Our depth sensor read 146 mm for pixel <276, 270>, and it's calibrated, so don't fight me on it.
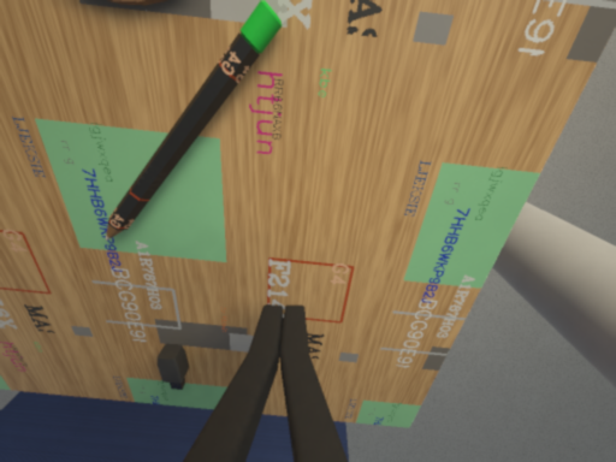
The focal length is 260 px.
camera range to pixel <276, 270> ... 146 mm.
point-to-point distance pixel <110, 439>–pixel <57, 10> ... 591 mm.
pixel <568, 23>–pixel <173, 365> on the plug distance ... 252 mm.
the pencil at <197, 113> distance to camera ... 102 mm.
